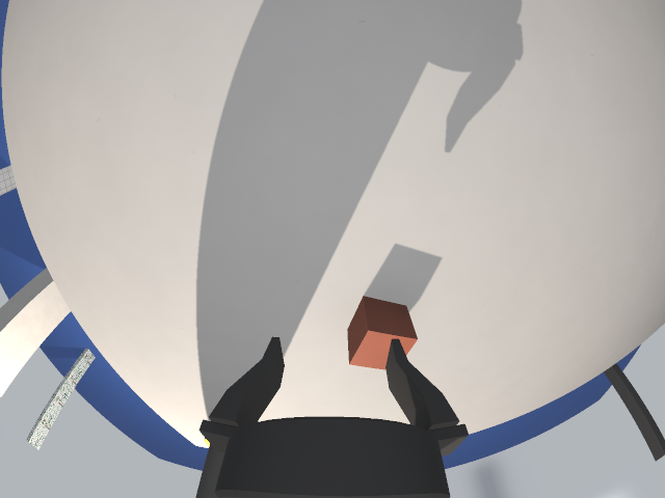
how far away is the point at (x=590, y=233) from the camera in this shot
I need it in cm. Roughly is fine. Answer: About 18 cm
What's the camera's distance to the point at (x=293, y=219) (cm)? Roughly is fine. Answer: About 18 cm
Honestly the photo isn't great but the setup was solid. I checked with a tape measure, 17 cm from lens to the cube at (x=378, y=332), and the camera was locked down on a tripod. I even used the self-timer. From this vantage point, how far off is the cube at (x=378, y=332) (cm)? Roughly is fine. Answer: 17 cm
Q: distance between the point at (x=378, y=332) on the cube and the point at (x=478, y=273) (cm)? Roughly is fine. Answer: About 10 cm
